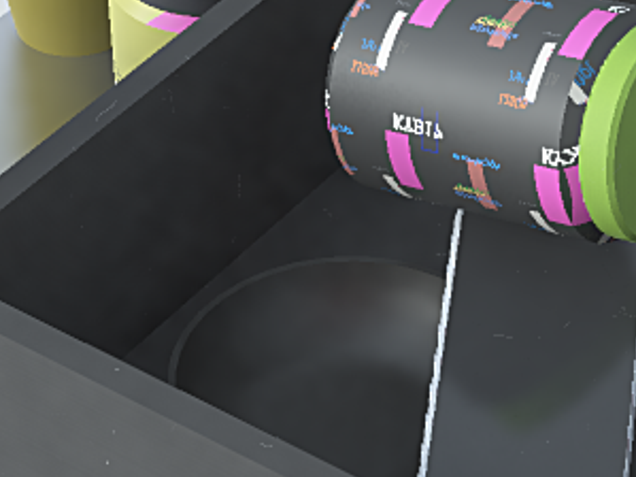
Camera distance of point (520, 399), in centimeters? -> It's about 119.9 cm away.
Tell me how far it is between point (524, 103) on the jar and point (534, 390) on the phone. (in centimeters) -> Roughly 11.3 cm.
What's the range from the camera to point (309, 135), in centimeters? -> Approximately 134.3 cm.
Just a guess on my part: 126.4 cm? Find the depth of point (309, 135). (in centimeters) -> Point (309, 135) sits about 134.3 cm away.
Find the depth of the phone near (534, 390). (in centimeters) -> Looks like 120.2 cm.
